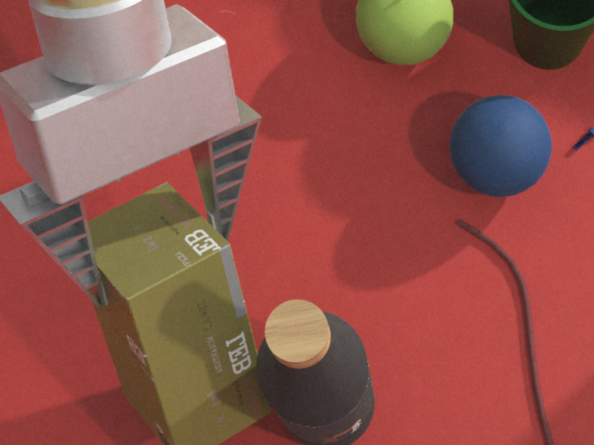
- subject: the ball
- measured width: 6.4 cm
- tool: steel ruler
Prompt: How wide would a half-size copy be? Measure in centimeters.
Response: That would be 3.2 cm.

